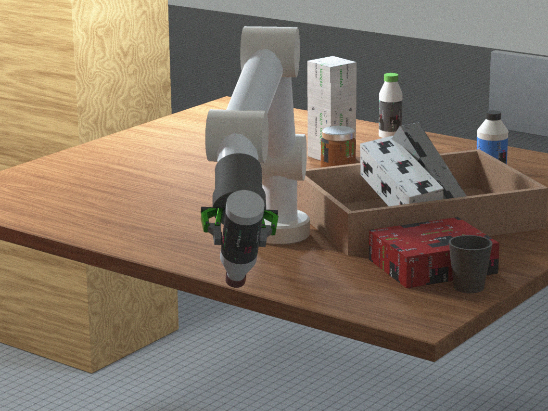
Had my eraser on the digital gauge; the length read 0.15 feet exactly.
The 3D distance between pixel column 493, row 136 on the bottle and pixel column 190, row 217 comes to 2.1 feet.
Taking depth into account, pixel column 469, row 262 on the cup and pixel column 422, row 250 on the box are 0.3 feet apart.
